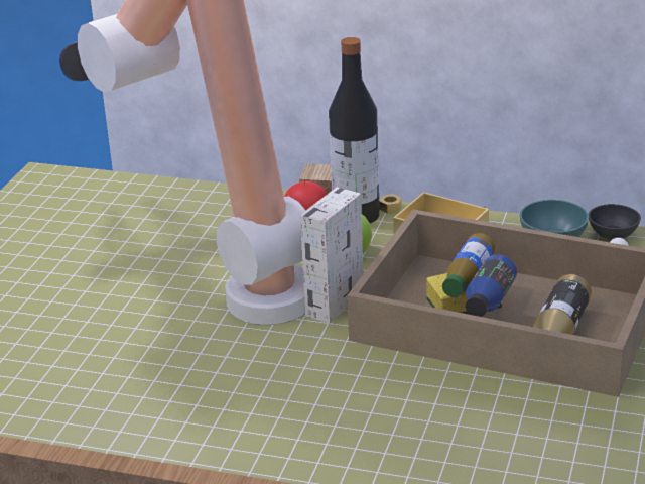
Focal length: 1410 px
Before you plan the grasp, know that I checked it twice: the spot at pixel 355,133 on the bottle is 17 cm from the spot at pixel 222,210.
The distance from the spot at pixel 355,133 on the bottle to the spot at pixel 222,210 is 17 cm.
